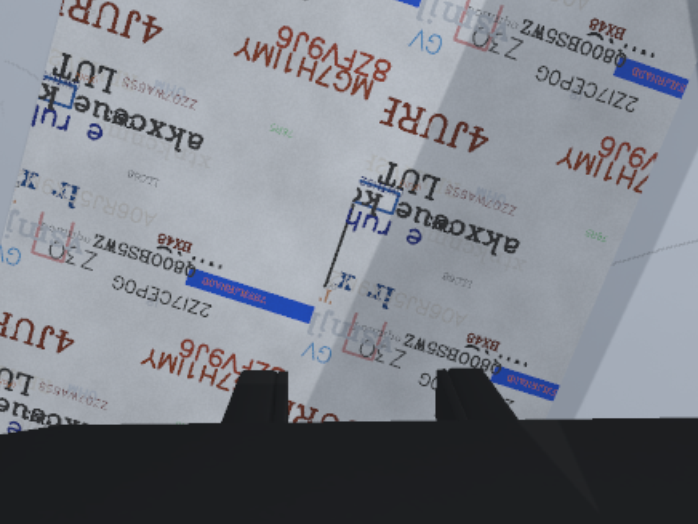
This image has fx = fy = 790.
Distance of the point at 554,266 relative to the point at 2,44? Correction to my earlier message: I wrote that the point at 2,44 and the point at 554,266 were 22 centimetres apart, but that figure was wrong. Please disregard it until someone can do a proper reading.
20.8 centimetres
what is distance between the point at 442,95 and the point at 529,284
7.5 centimetres
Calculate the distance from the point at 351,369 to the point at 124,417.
8.7 centimetres
